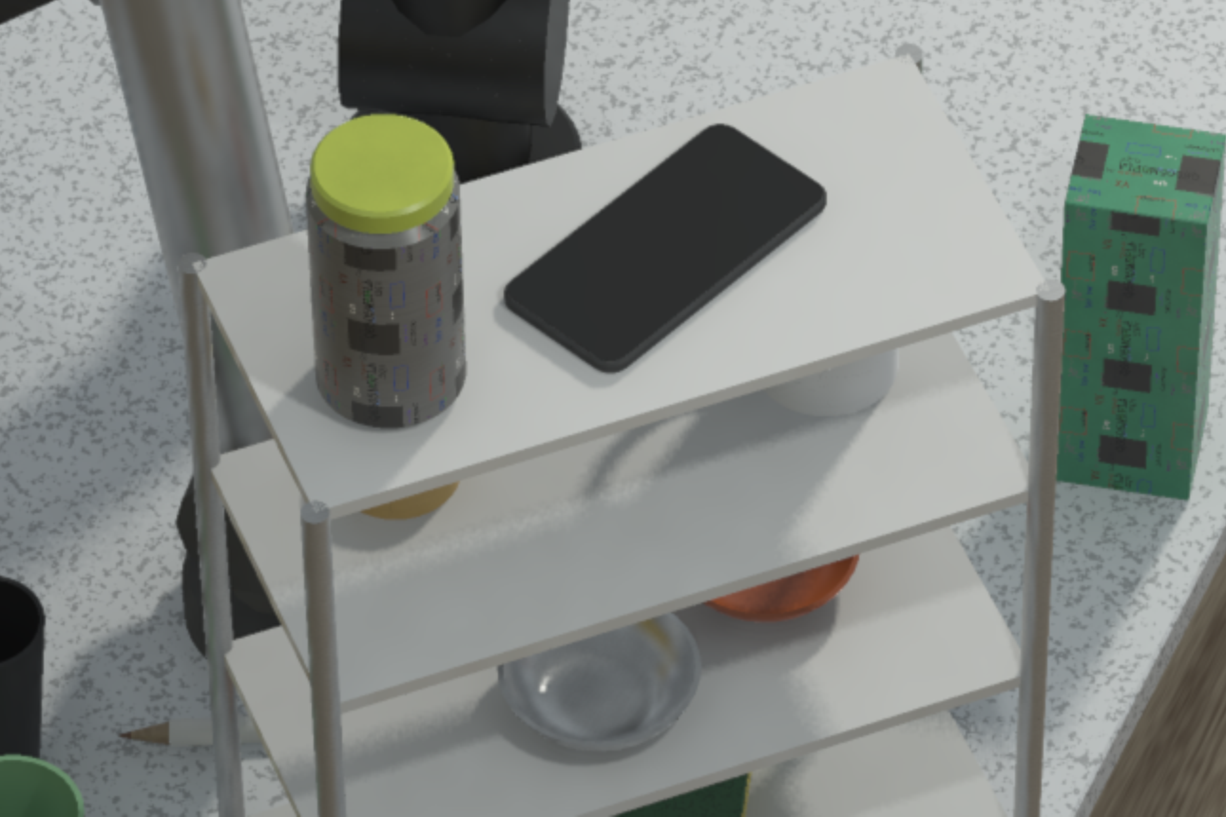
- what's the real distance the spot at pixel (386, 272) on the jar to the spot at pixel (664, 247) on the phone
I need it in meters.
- around 0.2m
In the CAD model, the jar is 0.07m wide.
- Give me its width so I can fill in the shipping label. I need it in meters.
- 0.07m
